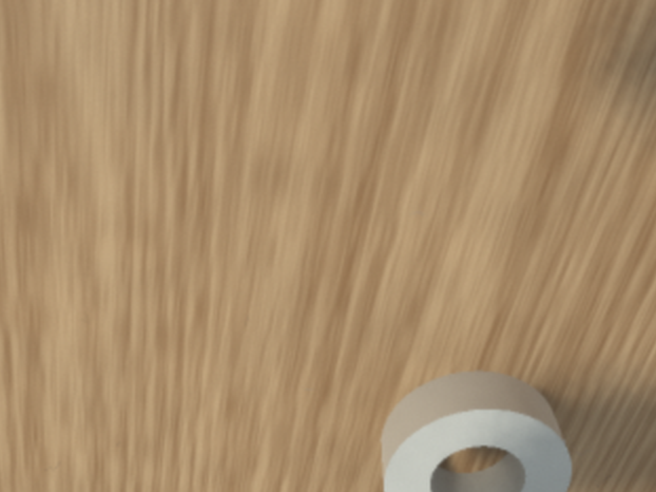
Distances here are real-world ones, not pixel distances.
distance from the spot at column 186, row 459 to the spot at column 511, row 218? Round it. 14 centimetres
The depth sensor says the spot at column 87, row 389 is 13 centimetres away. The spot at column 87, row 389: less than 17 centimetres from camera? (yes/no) Yes
